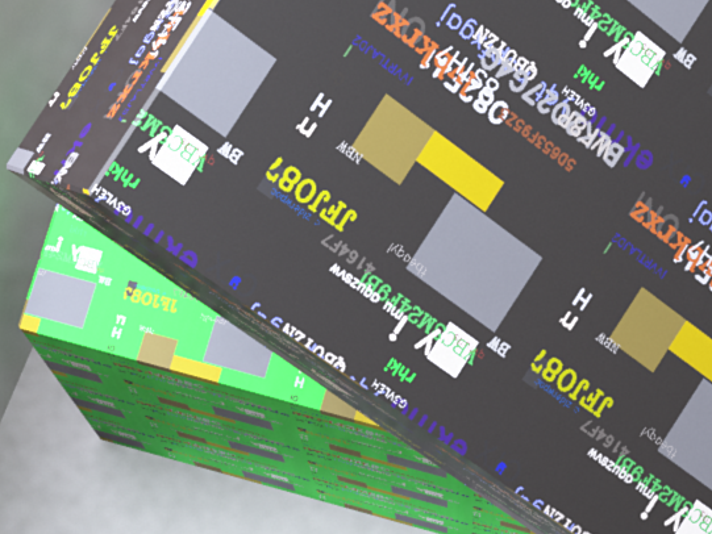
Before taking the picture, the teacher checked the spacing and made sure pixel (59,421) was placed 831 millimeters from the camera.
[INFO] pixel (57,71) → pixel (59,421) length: 123 millimeters
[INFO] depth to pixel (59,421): 831 millimeters
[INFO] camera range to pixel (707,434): 535 millimeters
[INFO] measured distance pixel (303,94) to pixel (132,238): 49 millimeters
